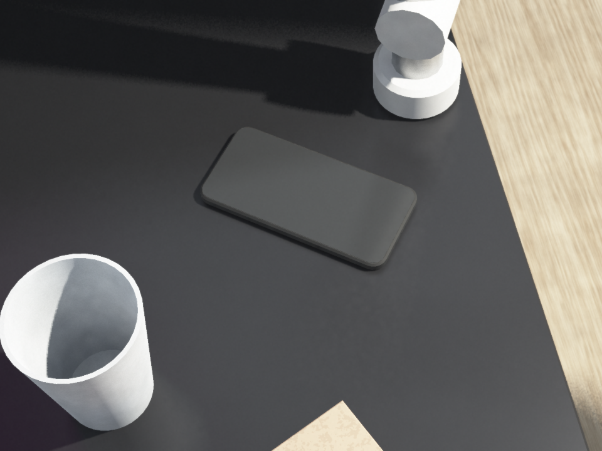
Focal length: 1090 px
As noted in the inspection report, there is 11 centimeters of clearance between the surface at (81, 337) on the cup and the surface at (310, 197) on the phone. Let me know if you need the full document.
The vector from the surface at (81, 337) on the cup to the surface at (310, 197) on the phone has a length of 11 centimeters.
